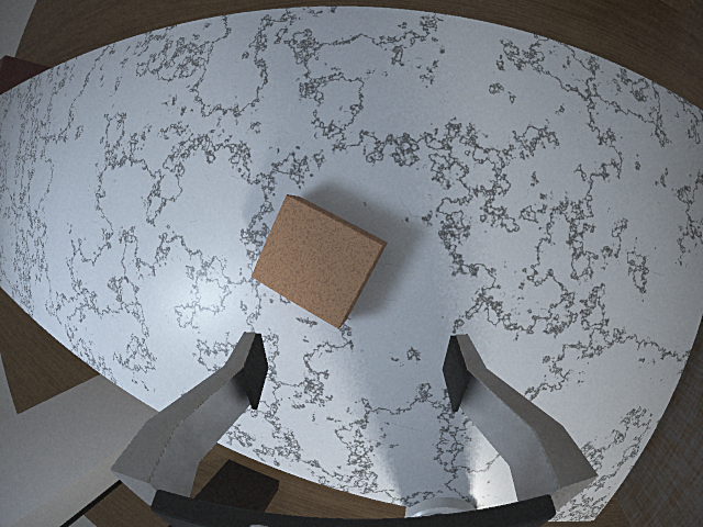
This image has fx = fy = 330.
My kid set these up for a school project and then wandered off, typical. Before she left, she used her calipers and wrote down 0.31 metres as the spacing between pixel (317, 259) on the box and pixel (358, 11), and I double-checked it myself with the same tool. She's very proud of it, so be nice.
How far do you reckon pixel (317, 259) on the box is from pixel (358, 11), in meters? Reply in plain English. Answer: It's 0.31 metres, as stated.
